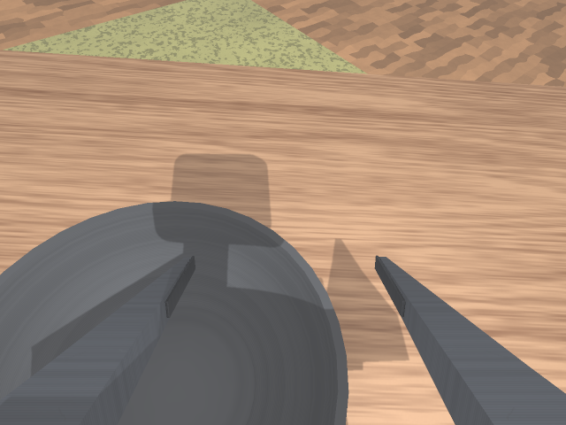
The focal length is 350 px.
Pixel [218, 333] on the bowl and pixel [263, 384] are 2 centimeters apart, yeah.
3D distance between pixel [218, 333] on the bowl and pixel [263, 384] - 2 centimeters
